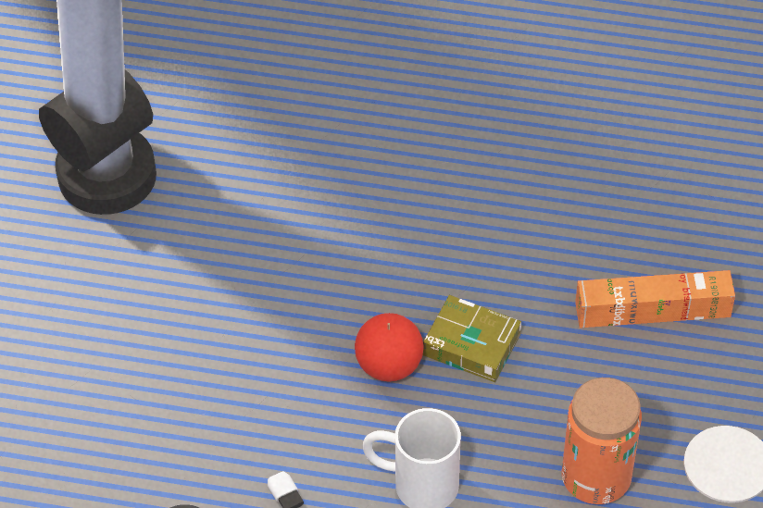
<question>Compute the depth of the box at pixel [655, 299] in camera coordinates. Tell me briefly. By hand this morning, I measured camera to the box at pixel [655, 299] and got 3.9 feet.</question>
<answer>The box at pixel [655, 299] has a depth from the camera of 3.9 feet.</answer>
